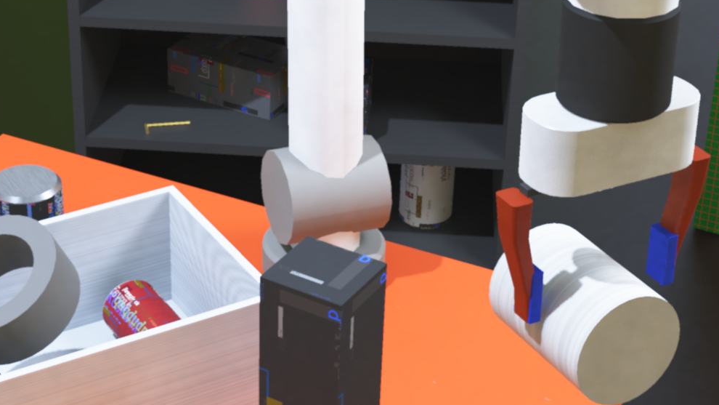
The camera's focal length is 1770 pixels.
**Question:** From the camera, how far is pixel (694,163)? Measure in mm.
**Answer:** 1153

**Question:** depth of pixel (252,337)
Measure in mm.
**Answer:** 1458

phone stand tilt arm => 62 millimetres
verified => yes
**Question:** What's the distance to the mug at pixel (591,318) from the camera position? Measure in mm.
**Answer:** 1118

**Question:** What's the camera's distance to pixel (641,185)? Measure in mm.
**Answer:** 3109

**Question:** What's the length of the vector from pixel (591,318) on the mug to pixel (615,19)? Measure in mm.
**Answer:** 194

